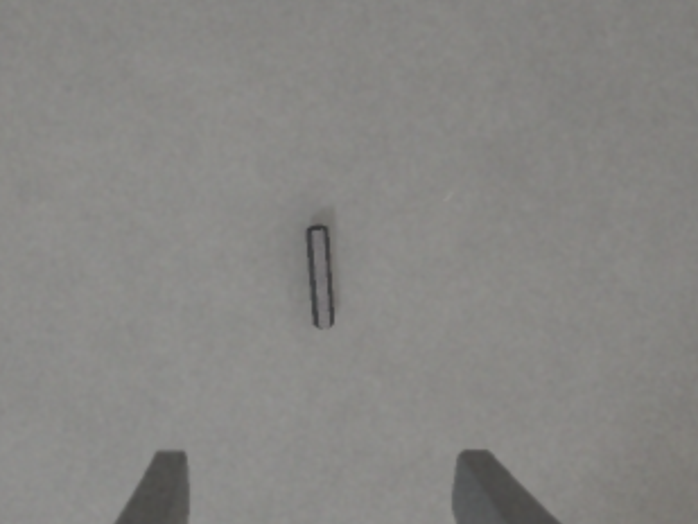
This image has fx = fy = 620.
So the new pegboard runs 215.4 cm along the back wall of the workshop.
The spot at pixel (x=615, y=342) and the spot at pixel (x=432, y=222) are 10.4 cm apart.
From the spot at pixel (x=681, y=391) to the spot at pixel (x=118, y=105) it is 27.9 cm.
